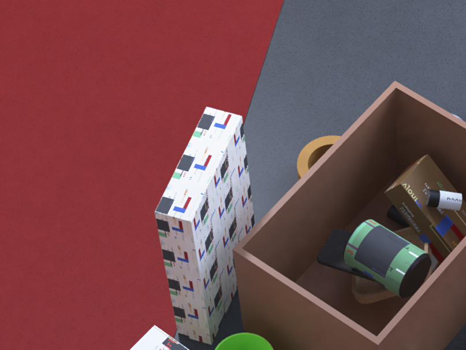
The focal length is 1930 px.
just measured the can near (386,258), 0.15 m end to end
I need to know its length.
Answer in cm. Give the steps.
Real size = 15.0 cm (from the question)
No estimate is needed, so the answer is 15.0 cm.
